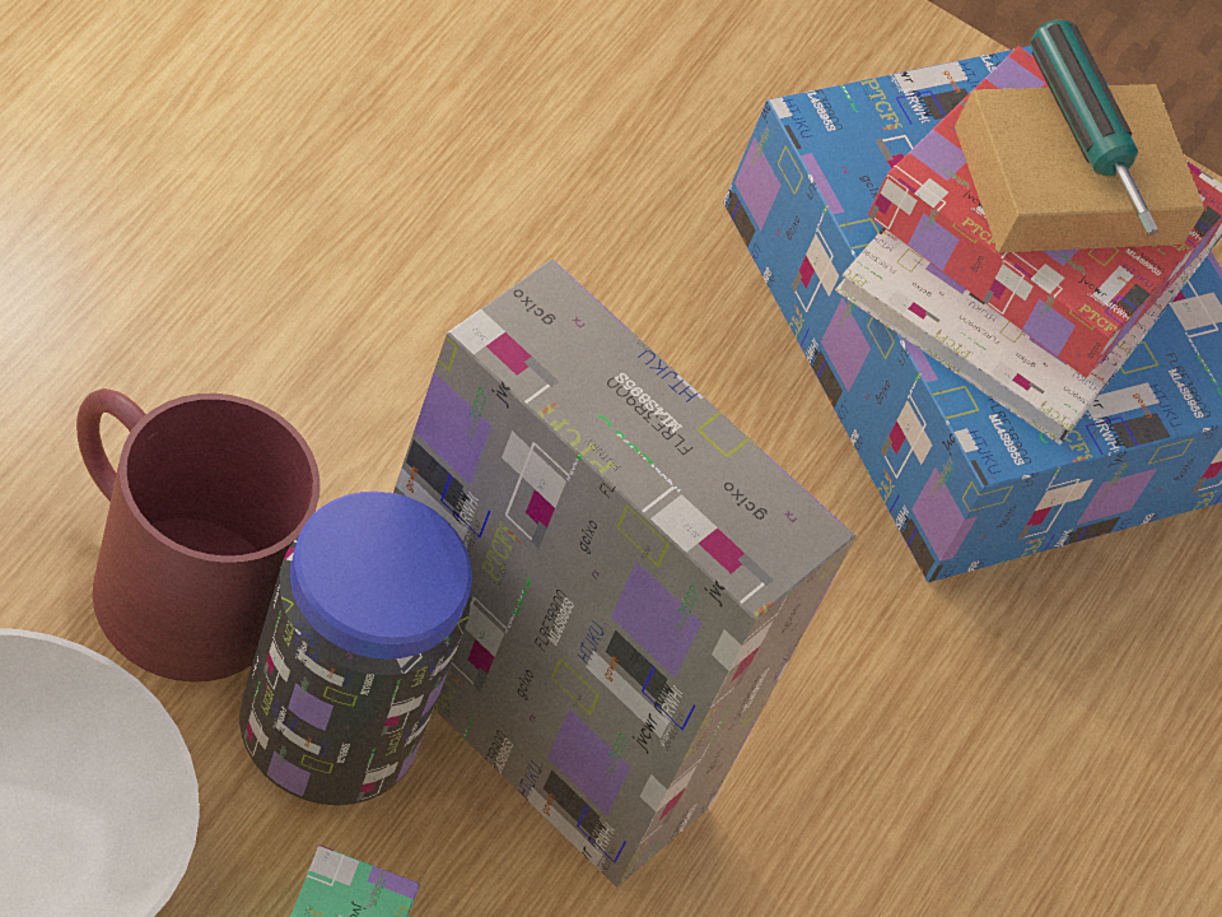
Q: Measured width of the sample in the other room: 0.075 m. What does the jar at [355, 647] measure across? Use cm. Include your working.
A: Distance ≈ 136.4 cm
Edge pixels: (268, 614), (443, 682)
Apparent span = √((443 - 268)² + (682 - 614)²) = 188 px
Focal length ≈ 3470 px
Real span = distance · apparent span / focal length = 136.4 · 188 / 3470 = 7.4 cm
